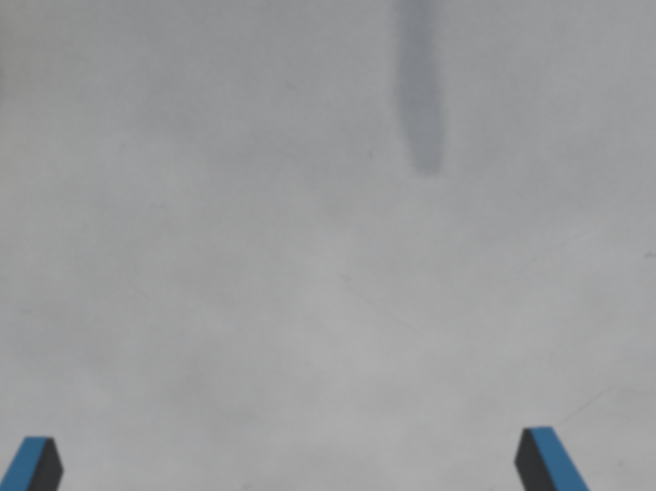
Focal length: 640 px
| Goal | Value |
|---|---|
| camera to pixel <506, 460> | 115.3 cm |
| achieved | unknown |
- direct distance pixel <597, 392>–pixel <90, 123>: 16.3 cm
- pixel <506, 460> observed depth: 20.9 cm
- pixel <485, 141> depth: 15.6 cm
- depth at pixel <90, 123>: 14.6 cm
